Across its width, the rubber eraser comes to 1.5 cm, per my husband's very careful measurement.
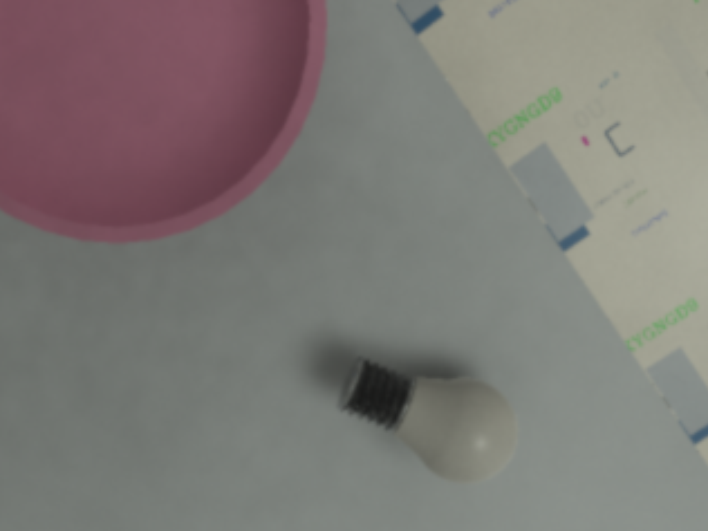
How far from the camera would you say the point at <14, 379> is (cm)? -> 19.3
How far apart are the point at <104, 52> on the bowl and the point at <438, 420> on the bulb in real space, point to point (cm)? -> 9.3
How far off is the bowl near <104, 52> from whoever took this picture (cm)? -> 17.5
